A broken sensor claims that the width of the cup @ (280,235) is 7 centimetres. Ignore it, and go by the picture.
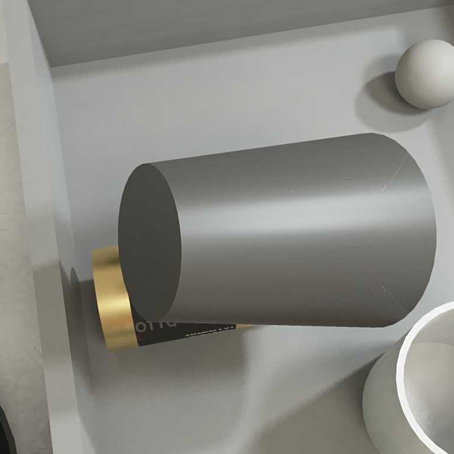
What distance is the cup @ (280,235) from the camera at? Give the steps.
Real size ≈ 7.3 cm
Edge pixels: (277, 145), (277, 324)
Size in pixels = 324 - 145 = 179 px
Focal length ≈ 790 px
Depth = focal length × real size / size in pixels = 790 × 7.3 / 179 = 32.2 cm
